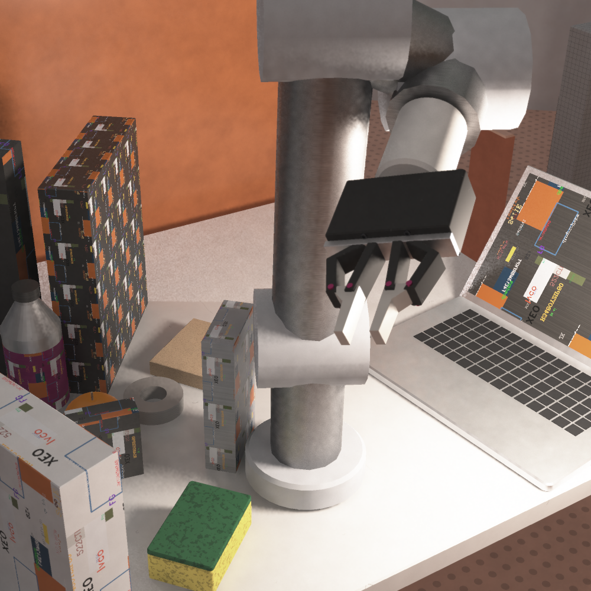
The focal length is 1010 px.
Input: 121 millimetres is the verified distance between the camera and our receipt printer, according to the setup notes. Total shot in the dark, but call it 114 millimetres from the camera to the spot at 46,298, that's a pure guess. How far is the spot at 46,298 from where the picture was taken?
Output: 1420 millimetres.
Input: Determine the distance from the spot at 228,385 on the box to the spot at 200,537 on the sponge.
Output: 162 millimetres.
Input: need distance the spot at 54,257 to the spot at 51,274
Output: 24 millimetres.
